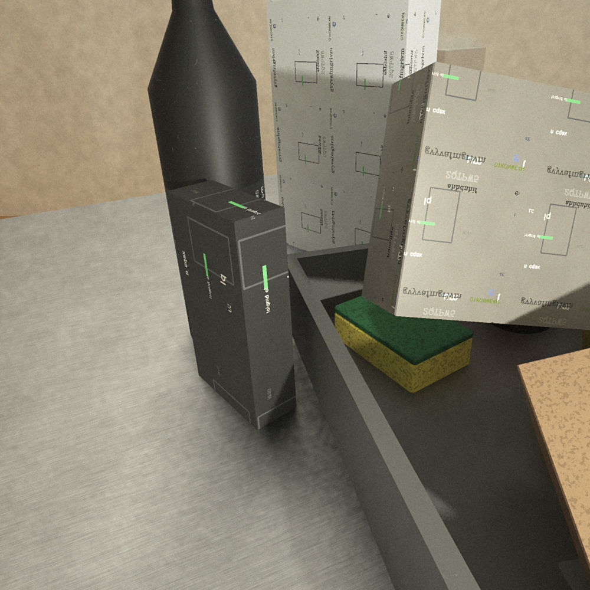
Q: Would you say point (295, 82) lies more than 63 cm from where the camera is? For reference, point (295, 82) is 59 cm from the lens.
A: no
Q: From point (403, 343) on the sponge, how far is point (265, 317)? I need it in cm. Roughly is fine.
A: approximately 13 cm
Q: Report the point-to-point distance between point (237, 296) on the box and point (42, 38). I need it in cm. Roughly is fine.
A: approximately 335 cm
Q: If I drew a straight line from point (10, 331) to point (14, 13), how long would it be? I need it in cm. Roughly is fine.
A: approximately 317 cm
